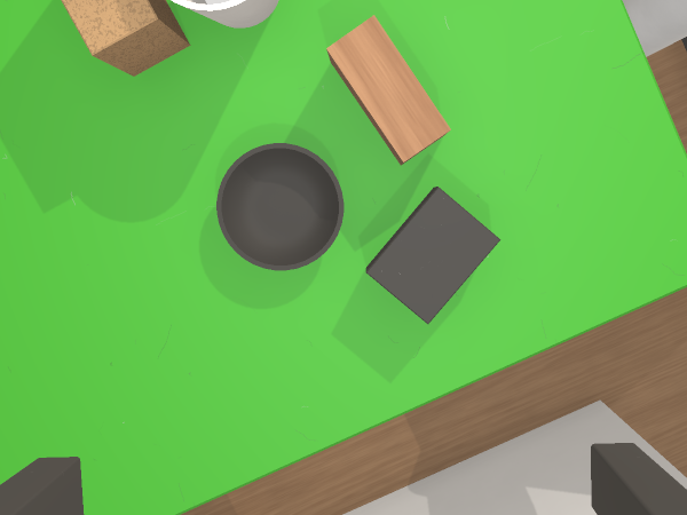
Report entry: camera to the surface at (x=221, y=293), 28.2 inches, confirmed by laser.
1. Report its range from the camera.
28.2 inches.
